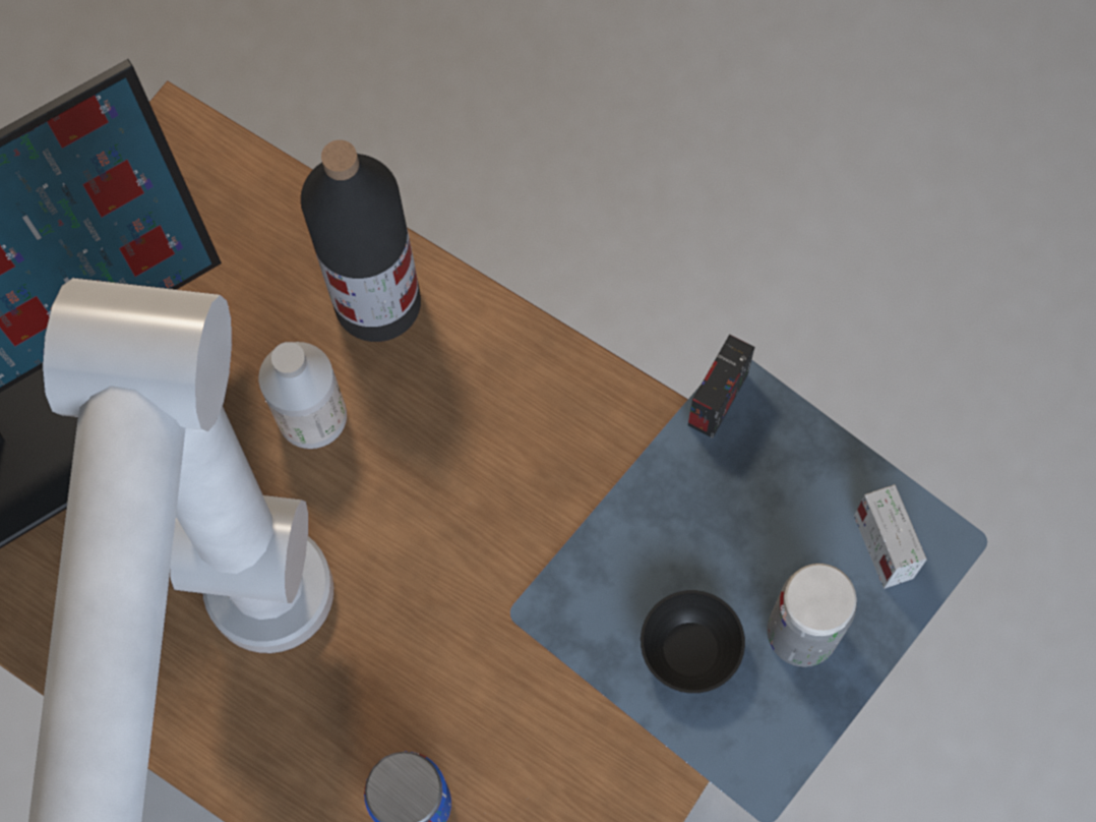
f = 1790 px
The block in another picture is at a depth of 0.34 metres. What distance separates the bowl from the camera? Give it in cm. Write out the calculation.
Actual size ≈ 9.7 cm
Edge pixels: (641, 641), (744, 641)
Size in pixels = 744 - 641 = 103 px
Depth = focal length * actual size / size in pixels = 1790 * 9.7 / 103 = 168.6 cm
